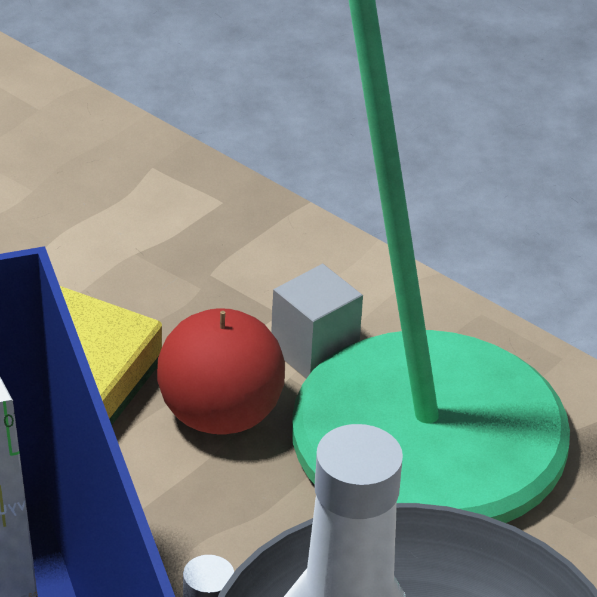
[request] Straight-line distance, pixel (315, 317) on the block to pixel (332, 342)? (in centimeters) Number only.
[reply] 2.6
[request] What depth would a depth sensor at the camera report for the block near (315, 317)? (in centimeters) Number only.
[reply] 134.4
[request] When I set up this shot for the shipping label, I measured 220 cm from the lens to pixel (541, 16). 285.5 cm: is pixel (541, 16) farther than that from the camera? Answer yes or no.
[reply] no
